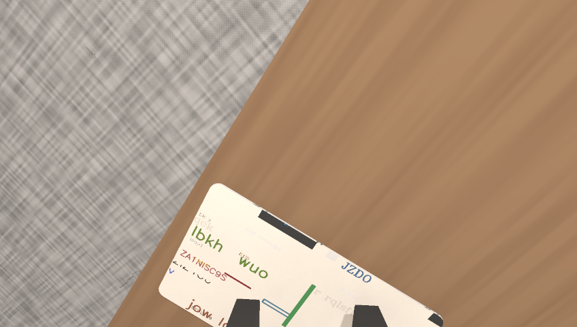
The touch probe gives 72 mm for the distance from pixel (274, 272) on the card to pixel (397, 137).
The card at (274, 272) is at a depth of 159 mm.
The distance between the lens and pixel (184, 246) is 164 mm.
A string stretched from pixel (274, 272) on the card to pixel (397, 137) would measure 72 mm.
